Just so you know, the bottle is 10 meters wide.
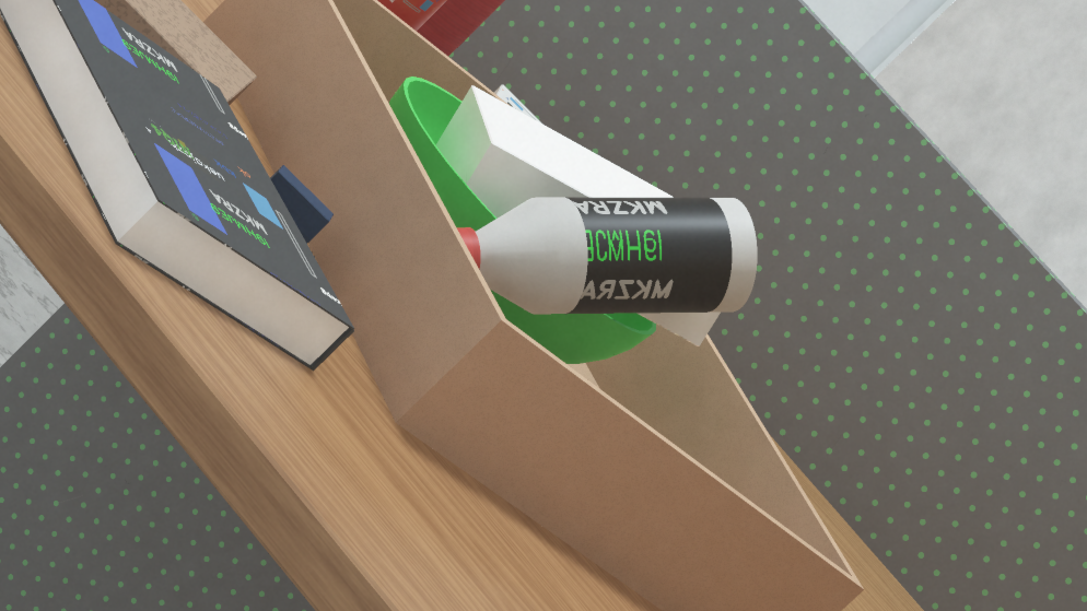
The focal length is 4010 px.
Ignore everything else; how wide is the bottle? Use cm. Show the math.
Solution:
10 meters can't be right, so I'll go by the picture.
Distance from the camera: about 210.6 cm
Endpoints: (606, 198), (606, 313)
Span in pixels = 313 - 198 = 115 px
Physical span = distance from the camera * span in pixels / focal length = 210.6 * 115 / 4010 = 6.0 cm
